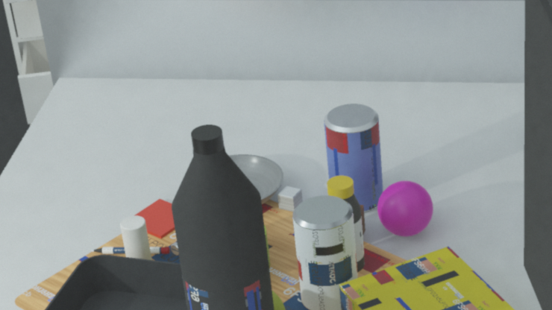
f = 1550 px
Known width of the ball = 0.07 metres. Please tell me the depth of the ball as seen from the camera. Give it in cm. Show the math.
True size ≈ 7.0 cm (from the question)
Endpoints: (377, 208), (433, 208)
Apparent size = 433 − 377 = 56 px
Depth = focal length × true size ÷ apparent size = 1550 × 7.0 ÷ 56 = 193.8 cm
